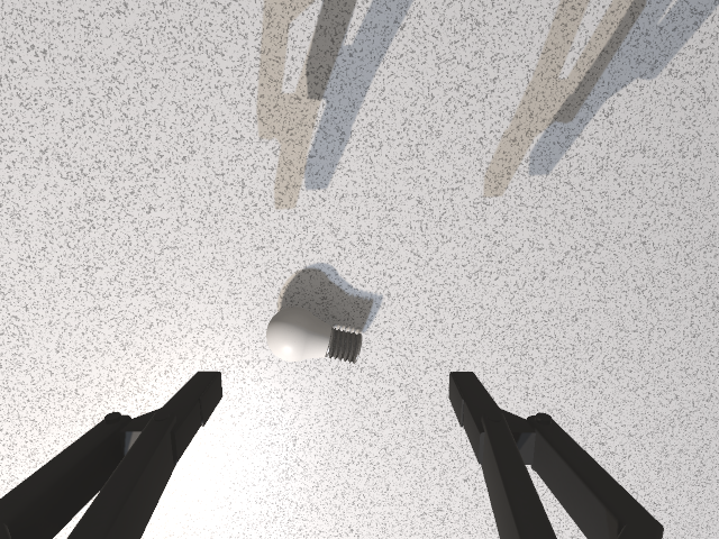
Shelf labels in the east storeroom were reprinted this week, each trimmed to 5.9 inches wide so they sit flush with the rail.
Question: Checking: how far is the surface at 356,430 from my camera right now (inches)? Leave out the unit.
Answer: 10.2

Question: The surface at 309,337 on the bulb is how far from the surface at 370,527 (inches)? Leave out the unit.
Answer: 6.1

